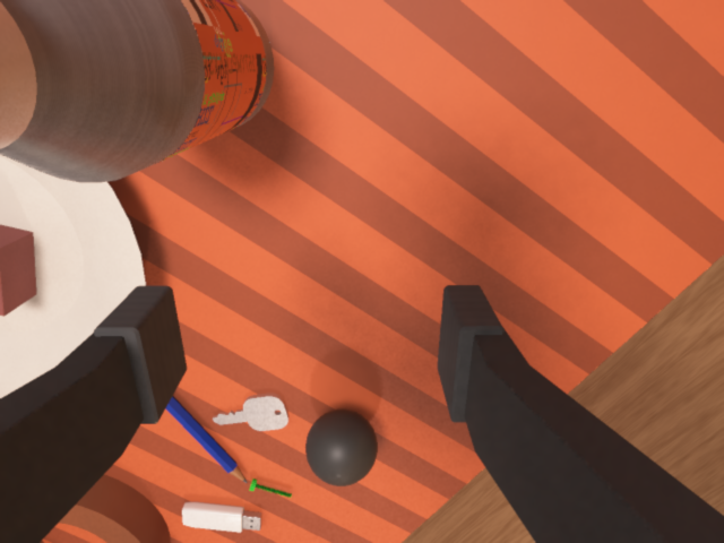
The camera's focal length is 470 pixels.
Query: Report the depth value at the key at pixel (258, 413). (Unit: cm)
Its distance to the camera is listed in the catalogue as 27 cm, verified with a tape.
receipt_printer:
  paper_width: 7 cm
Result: 27
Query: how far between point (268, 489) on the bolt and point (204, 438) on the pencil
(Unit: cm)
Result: 5.5
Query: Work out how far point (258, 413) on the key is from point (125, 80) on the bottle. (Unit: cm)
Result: 21.4
